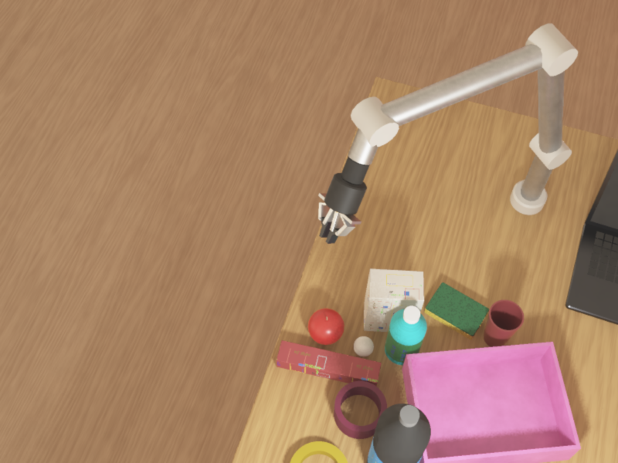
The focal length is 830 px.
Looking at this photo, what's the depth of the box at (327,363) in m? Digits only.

1.61

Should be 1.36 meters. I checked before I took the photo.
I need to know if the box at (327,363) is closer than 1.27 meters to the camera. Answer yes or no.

no

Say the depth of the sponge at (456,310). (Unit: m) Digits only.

1.42

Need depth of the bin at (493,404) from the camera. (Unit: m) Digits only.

1.36

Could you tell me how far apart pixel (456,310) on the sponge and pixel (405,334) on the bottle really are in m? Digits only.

0.16

